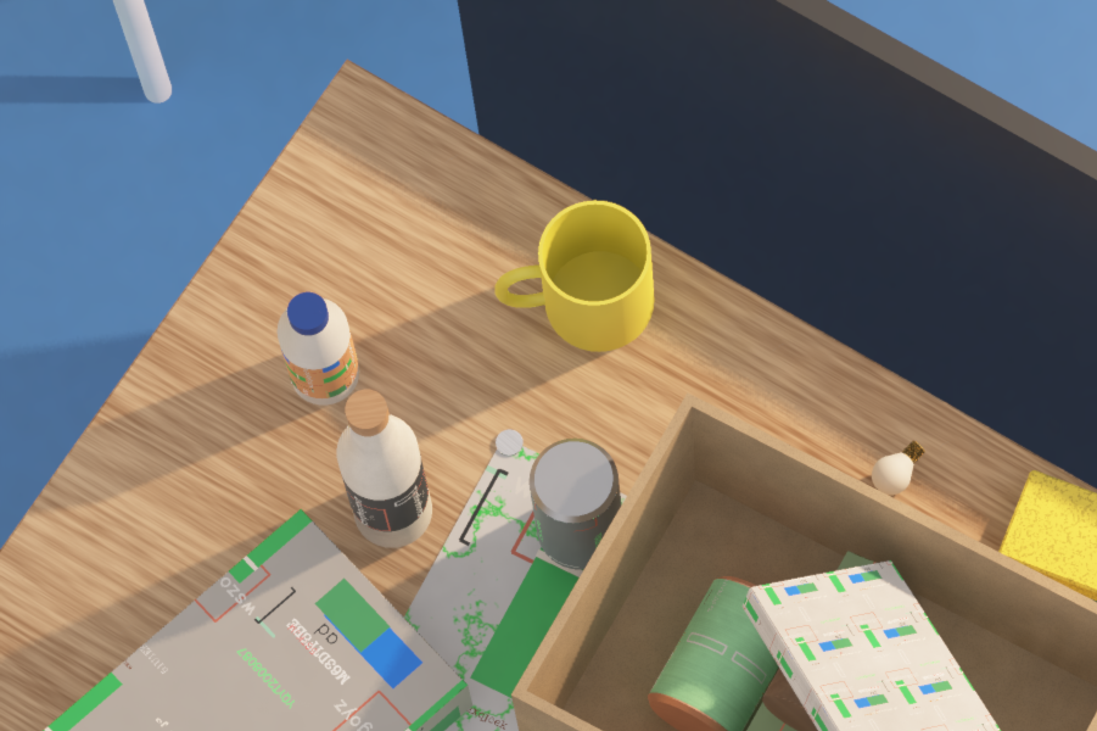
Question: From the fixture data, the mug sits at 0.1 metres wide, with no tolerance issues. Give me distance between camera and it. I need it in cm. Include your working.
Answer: Real size = 10.0 cm, as given
Endpoints: (539, 241), (653, 310)
Size in pixels = sqrt((653 - 539)**2 + (310 - 241)**2) = 133 px
Focal length ~ 4280 px
Distance = focal length * real size / size in pixels = 4280 * 10.0 / 133 = 321.8 cm
